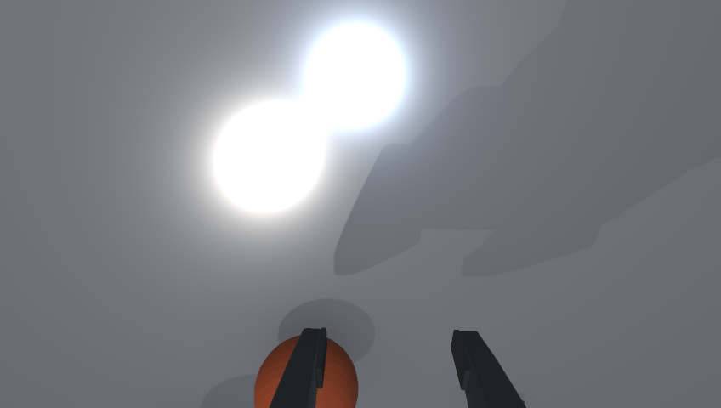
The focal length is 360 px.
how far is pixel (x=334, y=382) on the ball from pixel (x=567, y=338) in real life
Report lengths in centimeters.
10.9

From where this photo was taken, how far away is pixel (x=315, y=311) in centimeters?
16.1

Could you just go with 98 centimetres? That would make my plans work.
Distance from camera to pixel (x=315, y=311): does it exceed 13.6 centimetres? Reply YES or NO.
YES

